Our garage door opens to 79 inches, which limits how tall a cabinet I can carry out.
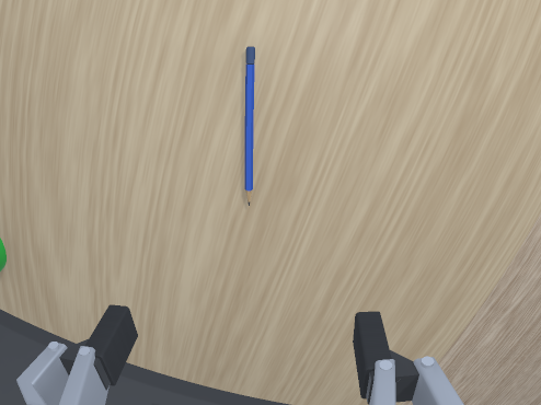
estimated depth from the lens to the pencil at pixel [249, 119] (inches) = 12
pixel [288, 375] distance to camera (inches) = 18
